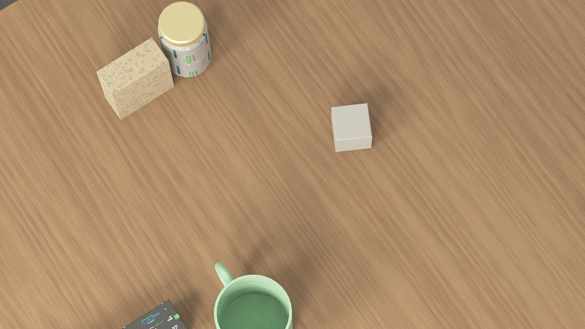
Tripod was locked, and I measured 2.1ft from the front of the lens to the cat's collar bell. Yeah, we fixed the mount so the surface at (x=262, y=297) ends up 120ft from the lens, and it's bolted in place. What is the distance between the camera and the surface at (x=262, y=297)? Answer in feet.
That 120ft doesn't fit this picture. I'd estimate 6.5ft.
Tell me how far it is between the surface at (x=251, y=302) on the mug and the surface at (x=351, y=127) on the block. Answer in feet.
~0.8ft
